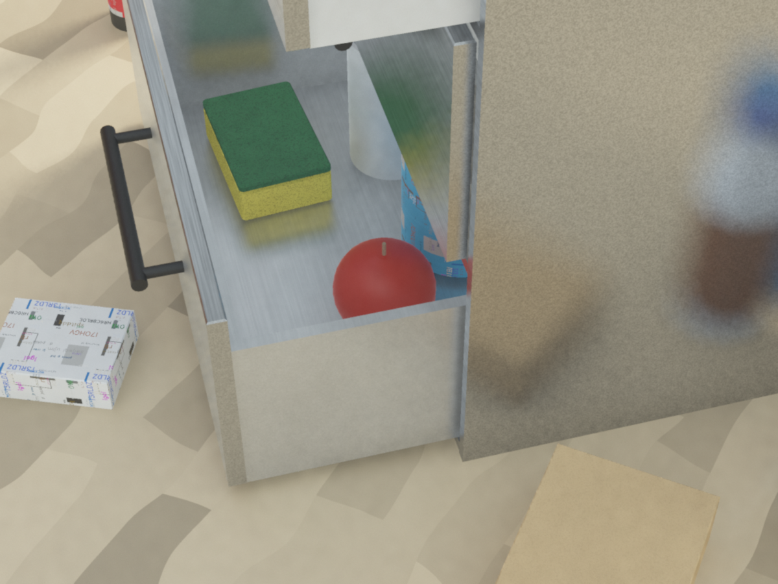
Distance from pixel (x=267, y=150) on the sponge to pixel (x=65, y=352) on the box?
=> About 22.3 cm, straight-line.
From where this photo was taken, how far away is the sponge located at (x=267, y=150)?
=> That's 110.2 cm.
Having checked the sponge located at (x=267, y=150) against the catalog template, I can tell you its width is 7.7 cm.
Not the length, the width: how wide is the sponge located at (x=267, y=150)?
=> Using the given value, 7.7 cm.
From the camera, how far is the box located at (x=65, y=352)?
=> That's 98.3 cm.
